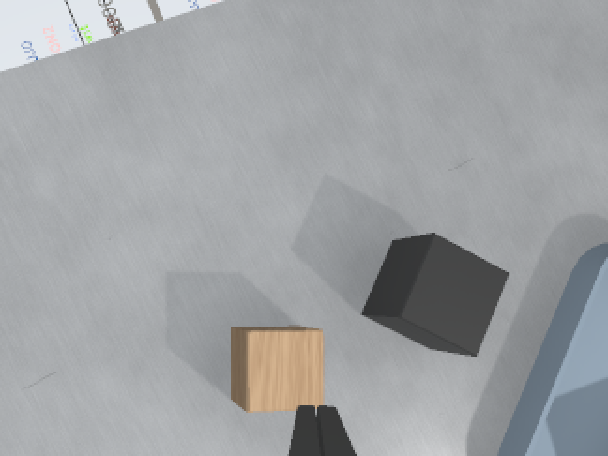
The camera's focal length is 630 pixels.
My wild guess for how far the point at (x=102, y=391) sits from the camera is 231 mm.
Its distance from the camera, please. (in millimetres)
260 mm.
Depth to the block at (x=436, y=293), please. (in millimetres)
271 mm.
